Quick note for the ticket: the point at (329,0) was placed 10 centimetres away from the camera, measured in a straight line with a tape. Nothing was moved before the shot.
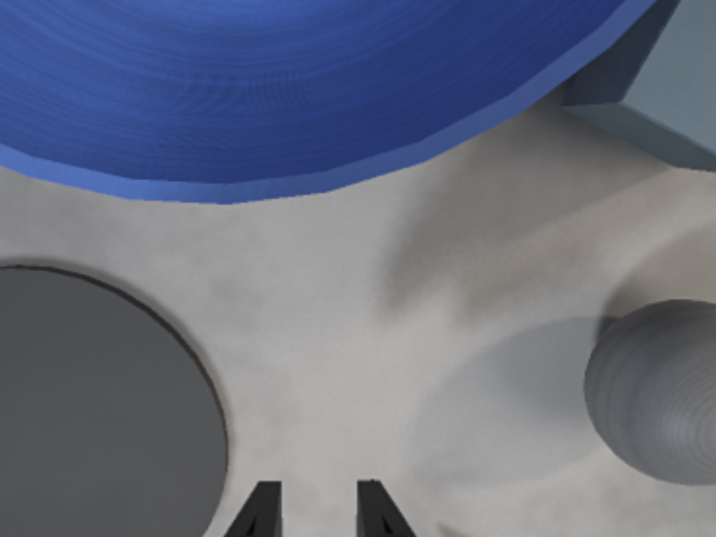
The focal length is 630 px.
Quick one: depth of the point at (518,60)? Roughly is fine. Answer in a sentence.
Measured from the camera, the point at (518,60) is 8 centimetres away.
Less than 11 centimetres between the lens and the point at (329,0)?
yes
